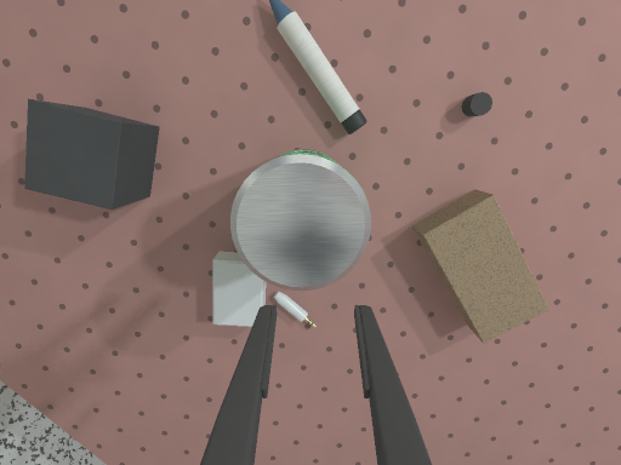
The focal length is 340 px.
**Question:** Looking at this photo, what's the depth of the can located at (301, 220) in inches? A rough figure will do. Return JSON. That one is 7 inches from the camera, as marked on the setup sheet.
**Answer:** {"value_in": 7}

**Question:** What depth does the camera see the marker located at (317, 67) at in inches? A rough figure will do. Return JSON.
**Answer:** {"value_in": 10}

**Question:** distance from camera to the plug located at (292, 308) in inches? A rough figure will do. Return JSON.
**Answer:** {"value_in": 12}

